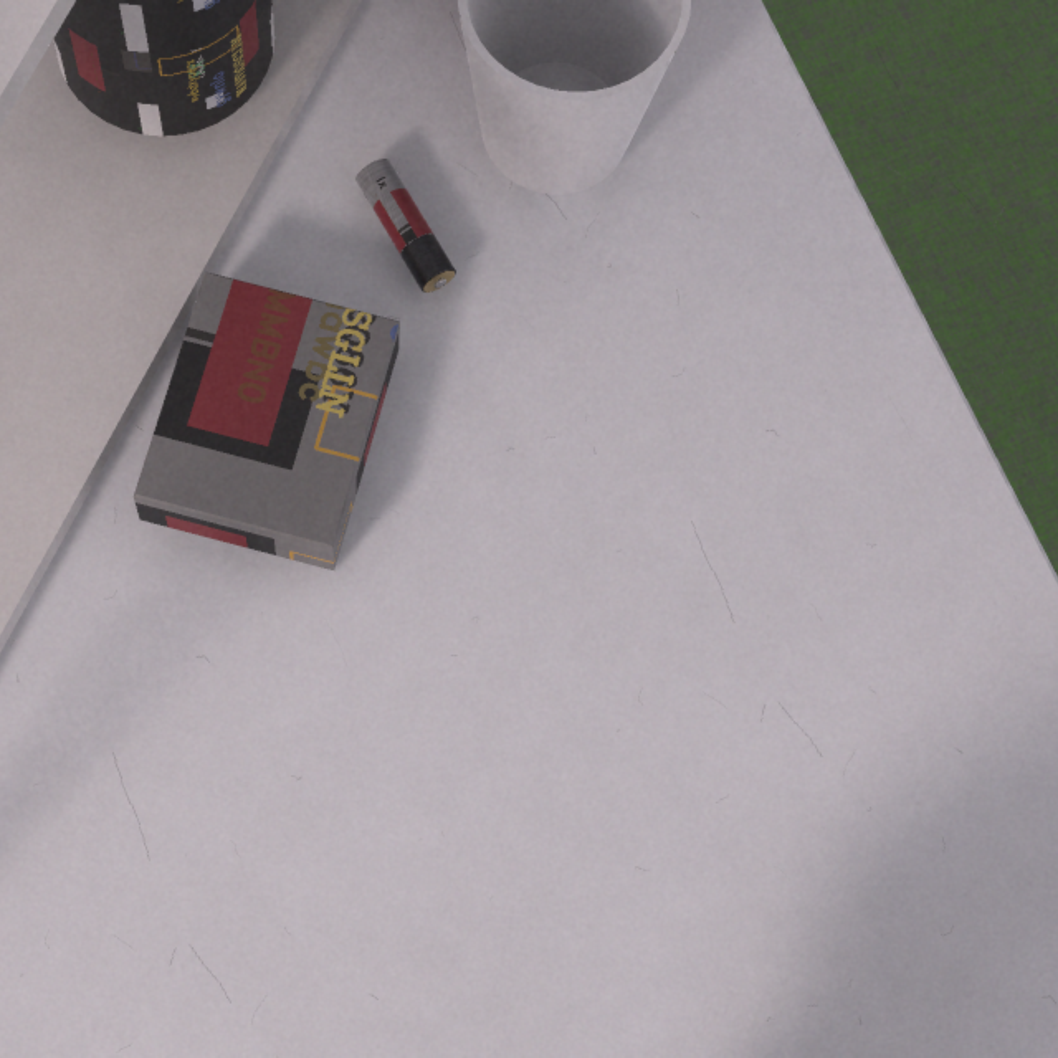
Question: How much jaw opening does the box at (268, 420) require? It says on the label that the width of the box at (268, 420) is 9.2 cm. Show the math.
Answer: True size ≈ 9.2 cm (from the question)
So the width is 9.2 cm.
